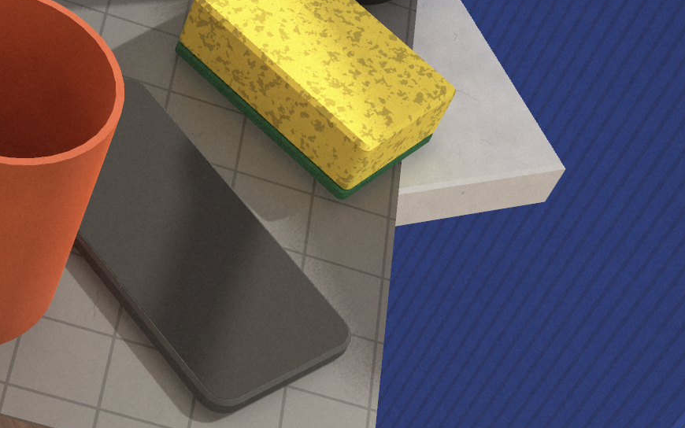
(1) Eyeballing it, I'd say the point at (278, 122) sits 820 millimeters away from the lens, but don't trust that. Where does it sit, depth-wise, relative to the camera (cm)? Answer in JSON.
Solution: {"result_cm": 81.5}
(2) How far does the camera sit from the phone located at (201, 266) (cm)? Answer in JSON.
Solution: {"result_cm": 75.4}
